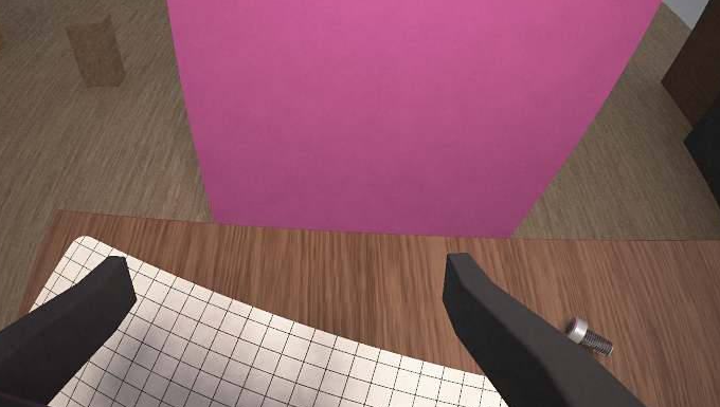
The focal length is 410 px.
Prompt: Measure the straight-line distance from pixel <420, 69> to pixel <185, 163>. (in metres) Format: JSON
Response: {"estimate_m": 1.118}

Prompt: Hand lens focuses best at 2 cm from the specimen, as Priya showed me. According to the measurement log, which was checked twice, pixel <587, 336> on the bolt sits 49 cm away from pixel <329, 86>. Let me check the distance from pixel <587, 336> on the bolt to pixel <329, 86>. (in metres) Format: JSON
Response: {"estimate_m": 0.49}

